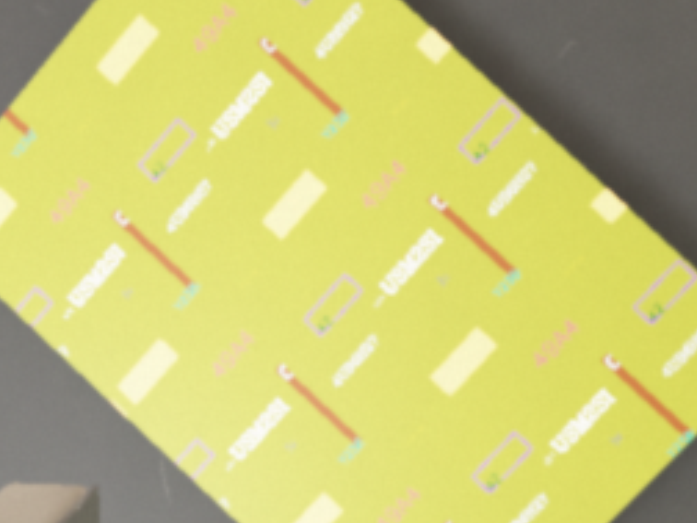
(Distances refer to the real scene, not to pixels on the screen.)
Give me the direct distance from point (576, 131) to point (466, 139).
Just about 3.8 cm.

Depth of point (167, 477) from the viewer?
38 cm.

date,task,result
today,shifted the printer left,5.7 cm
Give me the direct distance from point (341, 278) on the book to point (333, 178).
My estimate is 3.2 cm.

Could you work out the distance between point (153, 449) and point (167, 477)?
About 1.1 cm, straight-line.

